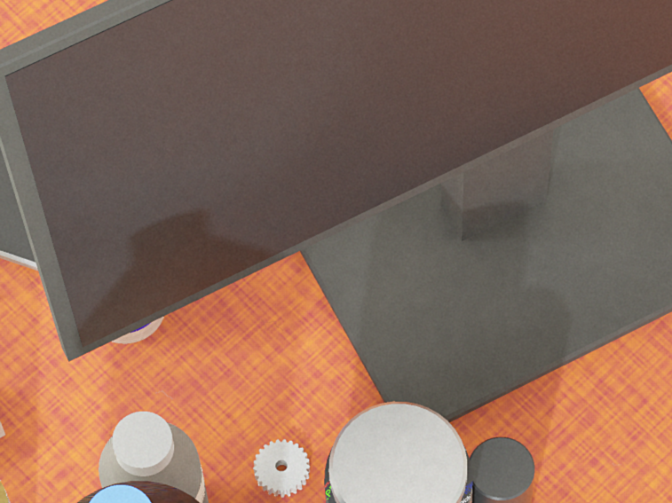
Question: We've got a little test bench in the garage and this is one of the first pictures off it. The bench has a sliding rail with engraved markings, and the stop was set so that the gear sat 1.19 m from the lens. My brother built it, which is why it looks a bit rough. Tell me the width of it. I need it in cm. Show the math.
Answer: Distance ≈ 119.0 cm (from the question)
Opposite edges: (254, 467), (309, 467)
Apparent span = 309 - 254 = 55 px
Focal length ≈ 2910 px
Physical span = distance × apparent span / focal length = 119.0 × 55 / 2910 = 2.2 cm
